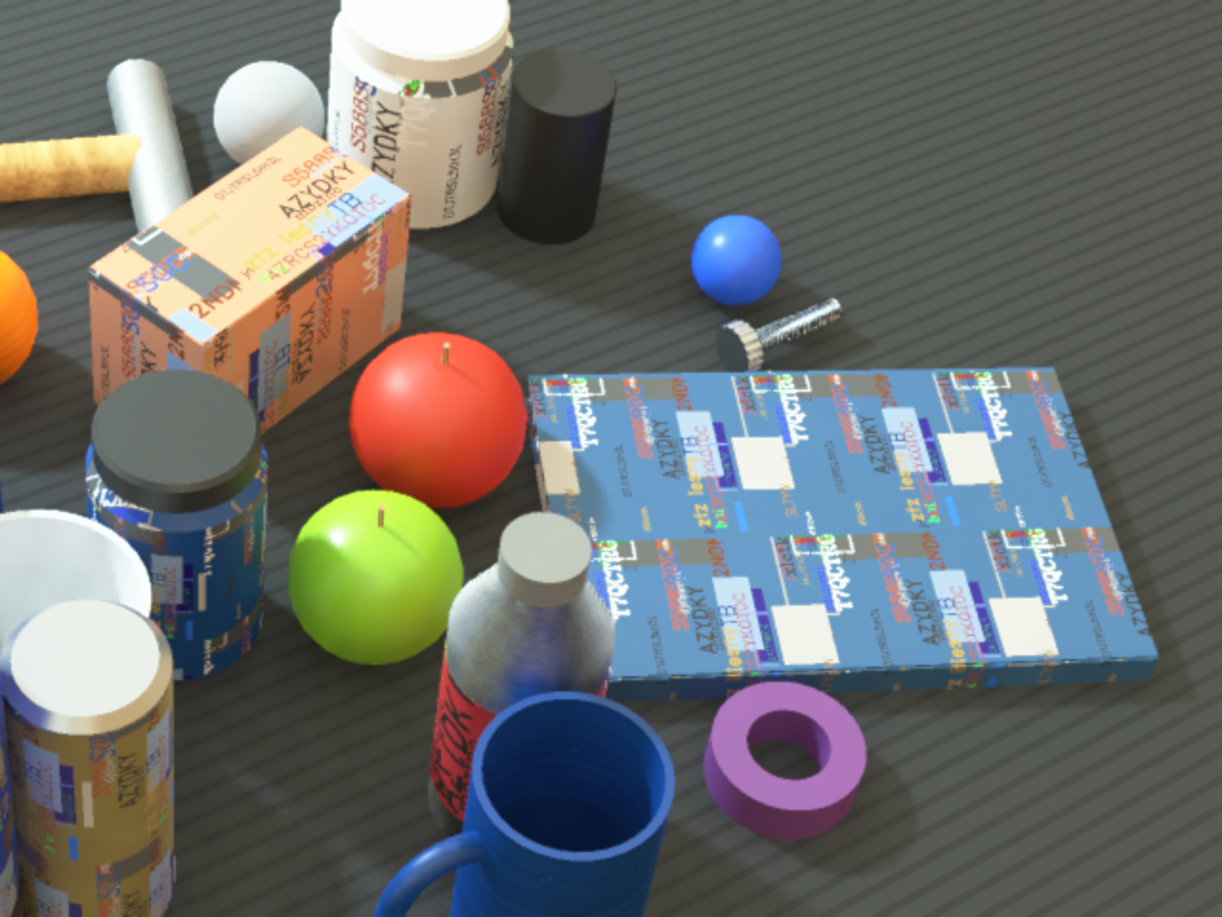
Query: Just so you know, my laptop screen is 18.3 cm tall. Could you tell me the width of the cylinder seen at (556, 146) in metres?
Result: 0.045 metres
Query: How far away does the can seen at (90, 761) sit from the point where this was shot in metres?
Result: 0.75 metres
